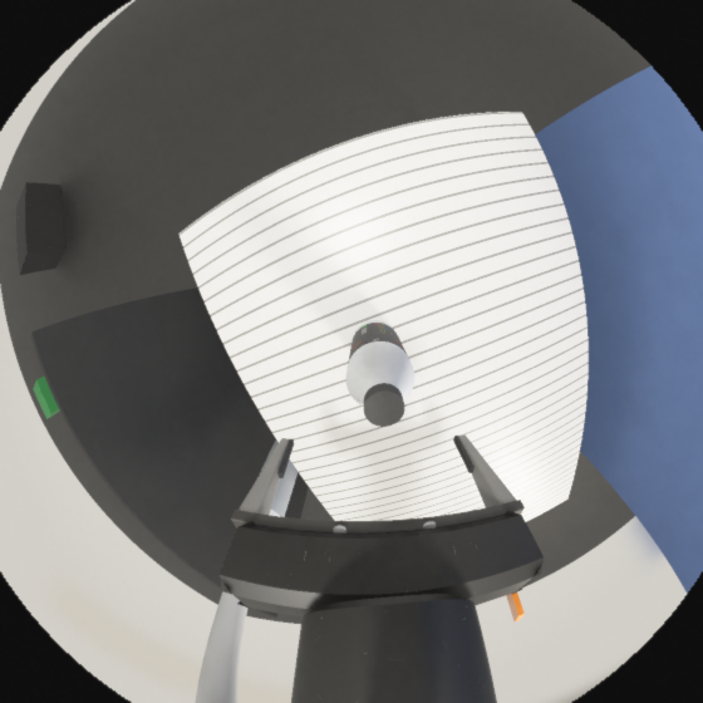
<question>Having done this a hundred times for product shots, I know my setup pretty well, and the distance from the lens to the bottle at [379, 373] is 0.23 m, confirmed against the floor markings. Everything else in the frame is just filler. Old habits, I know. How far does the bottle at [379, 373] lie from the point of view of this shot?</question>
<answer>The depth is 0.23 m.</answer>
